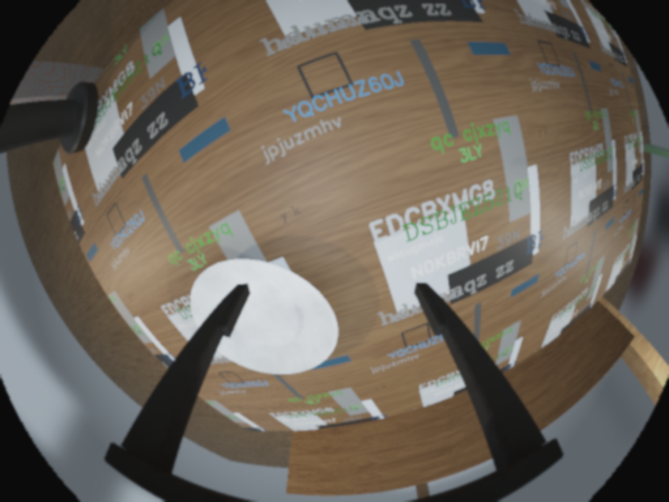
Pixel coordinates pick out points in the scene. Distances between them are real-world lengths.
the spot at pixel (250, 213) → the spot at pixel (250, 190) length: 2 cm.
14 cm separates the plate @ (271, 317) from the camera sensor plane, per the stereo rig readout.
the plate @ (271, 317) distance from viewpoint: 14 cm.
